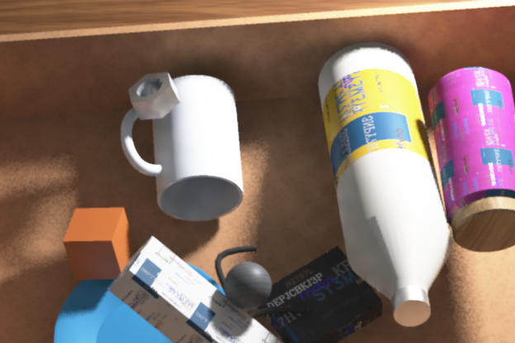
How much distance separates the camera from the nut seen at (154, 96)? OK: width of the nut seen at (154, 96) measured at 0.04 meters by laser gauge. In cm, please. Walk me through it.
True size ~ 4.0 cm (as stated)
Opposite edges: (133, 106), (174, 86)
Apparent size = sqrt((174 - 133)**2 + (106 - 86)**2) = 46 px
Focal length ~ 1950 px
Distance = focal length * true size / apparent size = 1950 * 4.0 / 46 = 169.6 cm
